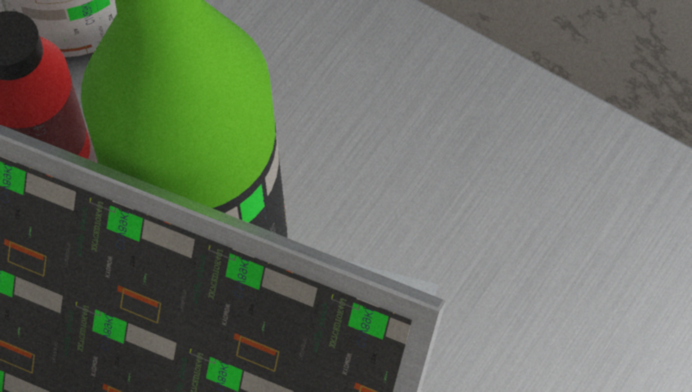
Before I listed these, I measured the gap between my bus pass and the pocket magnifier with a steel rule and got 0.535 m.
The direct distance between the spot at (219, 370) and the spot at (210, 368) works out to 0.004 m.
